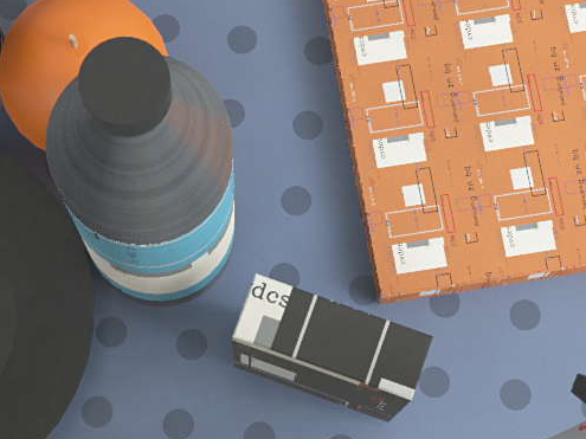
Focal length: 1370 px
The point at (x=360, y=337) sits 21.6 in from the camera.
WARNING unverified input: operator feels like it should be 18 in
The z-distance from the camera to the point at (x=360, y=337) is 21.6 in.
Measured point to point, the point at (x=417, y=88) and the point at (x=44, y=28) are 7 in apart.
